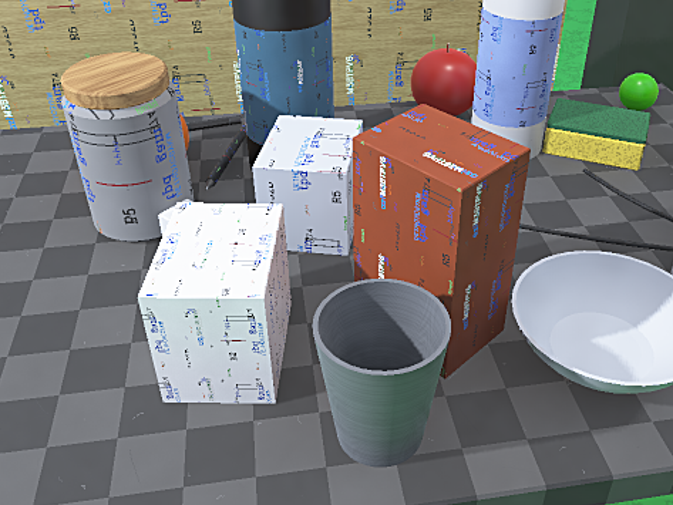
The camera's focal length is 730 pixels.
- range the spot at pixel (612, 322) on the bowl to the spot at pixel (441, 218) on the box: 19.5 cm
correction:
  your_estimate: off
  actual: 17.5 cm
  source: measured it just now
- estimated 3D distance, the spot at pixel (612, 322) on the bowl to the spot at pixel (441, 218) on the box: 17.5 cm
